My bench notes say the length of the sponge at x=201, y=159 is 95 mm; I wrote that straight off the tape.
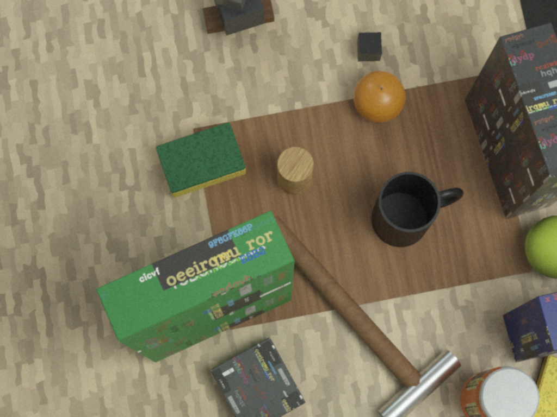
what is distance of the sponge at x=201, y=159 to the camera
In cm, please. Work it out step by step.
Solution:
Physical size: about 9.5 cm (as stated)
Endpoints: (164, 172), (238, 147)
Size in pixels = sqrt((238 - 164)^2 + (172 - 147)^2) = 78 px
Focal length: about 1070 px
Depth = focal length * physical size / size in pixels = 1070 * 9.5 / 78 = 130.3 cm
